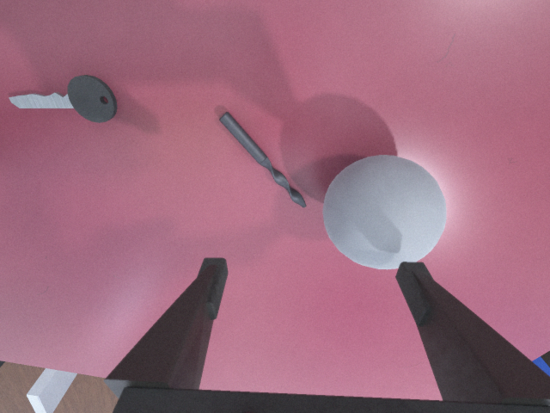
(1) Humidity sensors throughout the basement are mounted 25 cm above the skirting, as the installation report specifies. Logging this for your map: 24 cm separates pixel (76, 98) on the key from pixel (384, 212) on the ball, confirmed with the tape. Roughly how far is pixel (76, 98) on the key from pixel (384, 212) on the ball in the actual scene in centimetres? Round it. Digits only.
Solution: 24
